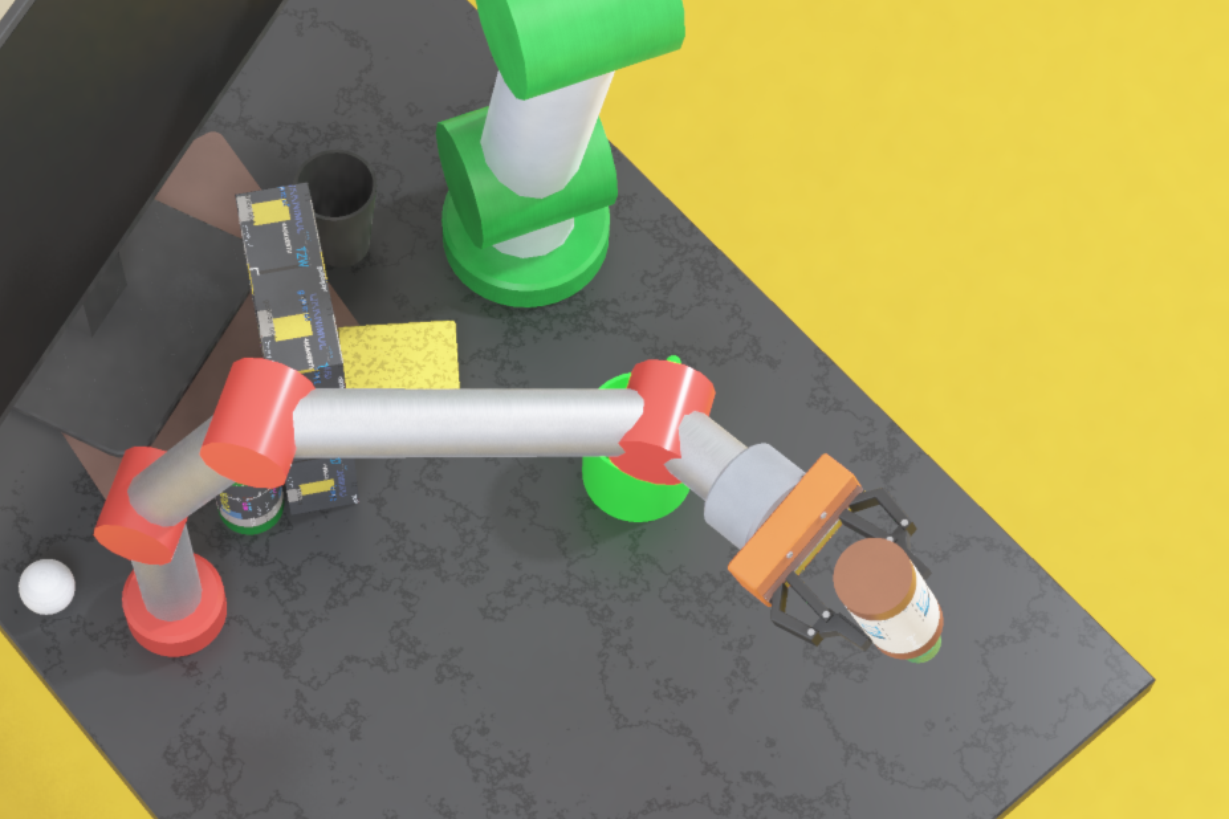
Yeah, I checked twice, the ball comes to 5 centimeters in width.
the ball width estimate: 5 centimeters
